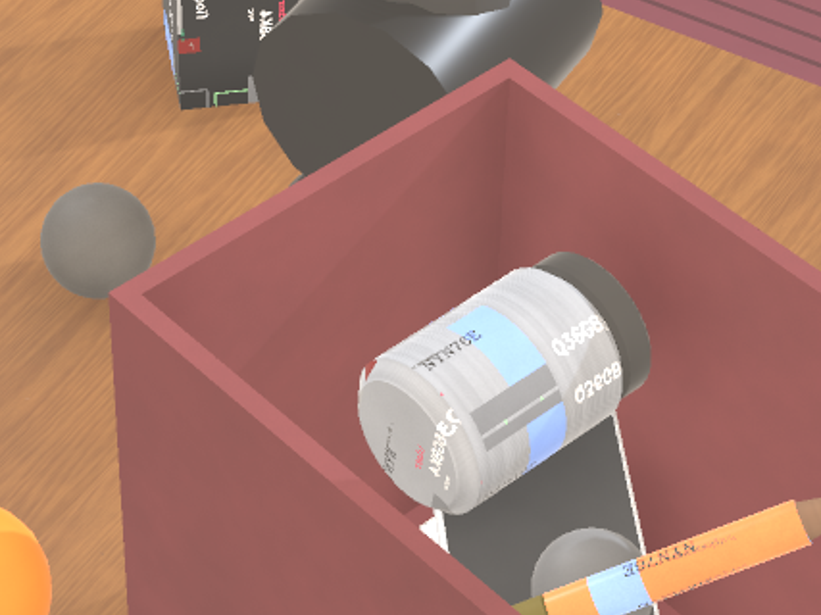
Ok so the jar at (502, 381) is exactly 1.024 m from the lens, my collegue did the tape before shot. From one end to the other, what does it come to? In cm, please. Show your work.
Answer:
Depth = 102.4 cm (your figure)
Opposite edges: (381, 462), (629, 296)
Apparent span = √((629 − 381)² + (462 − 296)²) = 298 px
Focal length ≈ 3030 px
Physical span = depth × apparent span / focal length = 102.4 × 298 / 3030 = 10.1 cm
